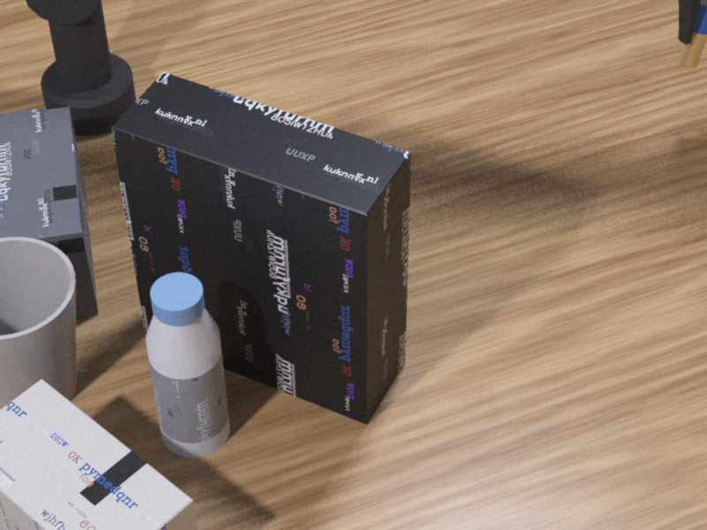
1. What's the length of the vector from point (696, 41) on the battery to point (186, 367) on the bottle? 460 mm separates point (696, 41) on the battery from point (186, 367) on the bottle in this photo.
460 mm
